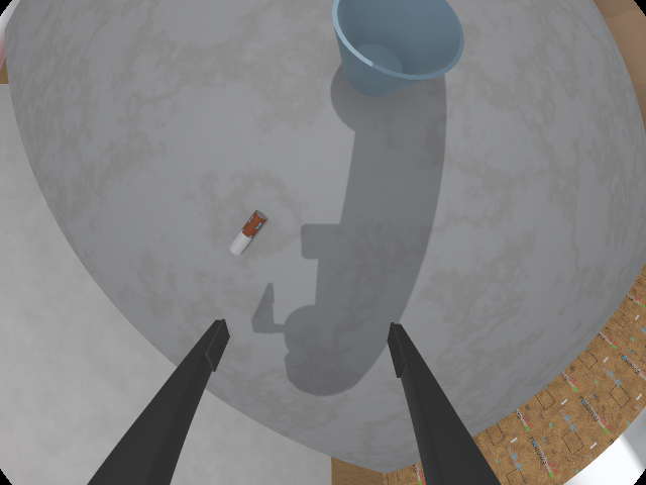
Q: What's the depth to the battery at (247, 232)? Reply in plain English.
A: 0.233 metres or so.
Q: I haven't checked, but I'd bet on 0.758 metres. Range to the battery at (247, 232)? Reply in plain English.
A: I'd say 0.233 metres.
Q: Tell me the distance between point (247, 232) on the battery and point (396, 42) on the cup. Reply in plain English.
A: That's roughly 0.233 metres.
